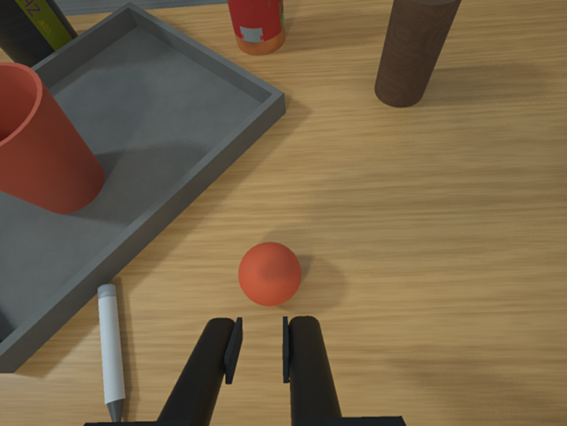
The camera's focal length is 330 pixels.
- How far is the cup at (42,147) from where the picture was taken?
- Close to 202 mm.
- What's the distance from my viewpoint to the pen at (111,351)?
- 207 mm.
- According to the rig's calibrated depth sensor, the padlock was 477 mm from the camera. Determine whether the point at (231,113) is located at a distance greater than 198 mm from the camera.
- yep
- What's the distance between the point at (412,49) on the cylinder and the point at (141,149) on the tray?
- The distance is about 224 mm.
